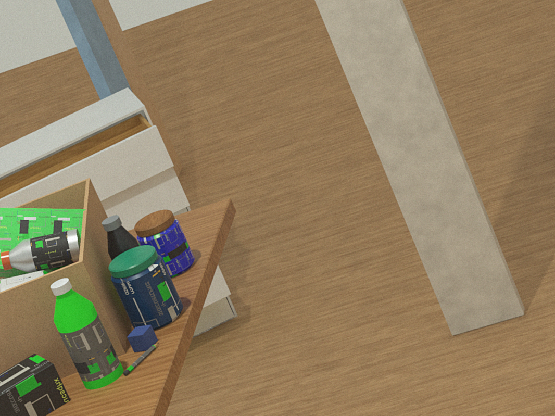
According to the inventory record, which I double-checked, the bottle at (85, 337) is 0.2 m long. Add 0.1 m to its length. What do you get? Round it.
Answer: 0.3 m
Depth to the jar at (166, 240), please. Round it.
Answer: About 4.4 m
